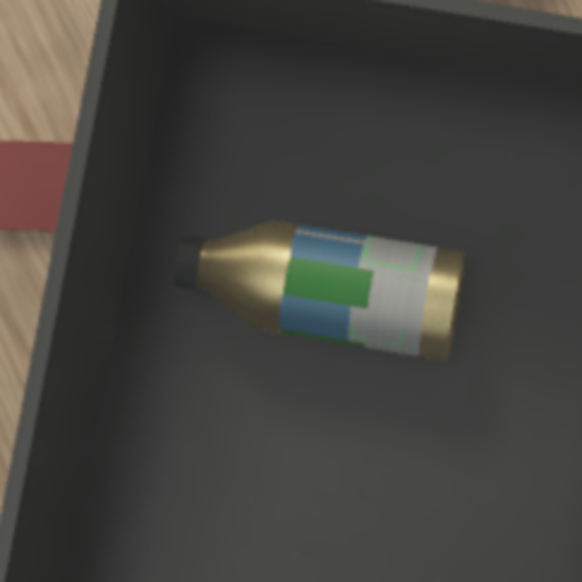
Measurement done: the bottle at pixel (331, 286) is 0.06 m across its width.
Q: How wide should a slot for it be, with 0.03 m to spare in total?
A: 0.09 m.
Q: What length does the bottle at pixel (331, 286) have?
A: 0.16 m.
